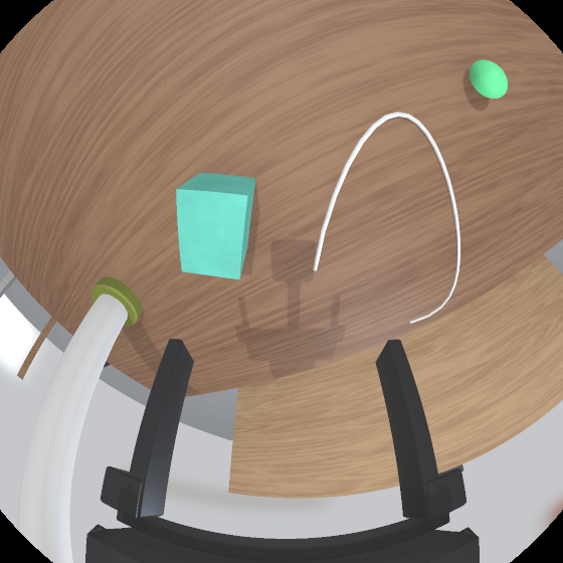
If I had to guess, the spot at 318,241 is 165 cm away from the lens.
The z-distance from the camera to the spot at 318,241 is 24 cm.
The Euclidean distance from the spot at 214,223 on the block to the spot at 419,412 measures 17 cm.
